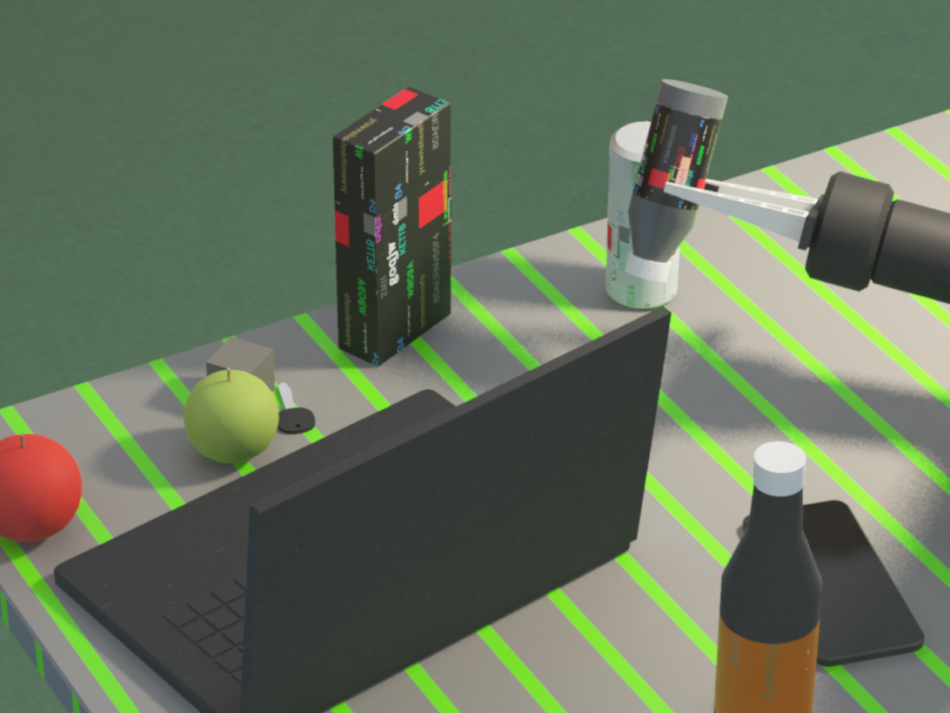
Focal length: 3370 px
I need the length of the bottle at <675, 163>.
Around 0.5 feet.
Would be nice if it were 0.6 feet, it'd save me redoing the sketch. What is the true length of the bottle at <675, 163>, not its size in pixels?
Around 0.5 feet.
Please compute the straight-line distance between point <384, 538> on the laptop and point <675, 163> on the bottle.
Around 1.4 feet.
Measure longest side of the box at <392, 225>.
Around 0.6 feet.
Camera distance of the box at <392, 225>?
Around 7.8 feet.
